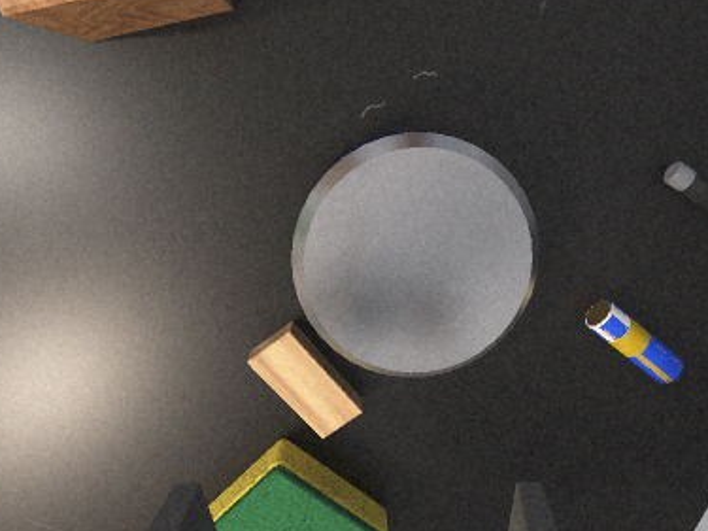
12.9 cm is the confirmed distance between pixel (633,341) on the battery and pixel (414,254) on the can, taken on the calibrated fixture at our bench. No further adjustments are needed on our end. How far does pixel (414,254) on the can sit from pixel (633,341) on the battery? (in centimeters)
12.9 cm

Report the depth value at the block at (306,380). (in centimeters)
23.7 cm

